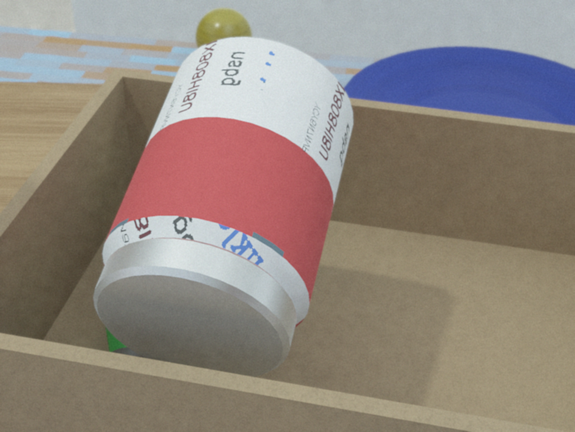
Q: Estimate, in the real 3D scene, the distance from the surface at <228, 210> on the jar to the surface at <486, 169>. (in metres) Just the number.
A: 0.195
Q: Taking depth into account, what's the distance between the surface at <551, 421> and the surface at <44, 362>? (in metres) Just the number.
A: 0.21
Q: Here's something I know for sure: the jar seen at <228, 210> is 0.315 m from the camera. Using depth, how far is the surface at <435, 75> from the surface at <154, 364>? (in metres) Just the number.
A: 0.396
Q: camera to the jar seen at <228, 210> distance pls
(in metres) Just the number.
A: 0.315
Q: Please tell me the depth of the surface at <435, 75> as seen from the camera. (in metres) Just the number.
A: 0.651
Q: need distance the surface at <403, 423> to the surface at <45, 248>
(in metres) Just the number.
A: 0.202
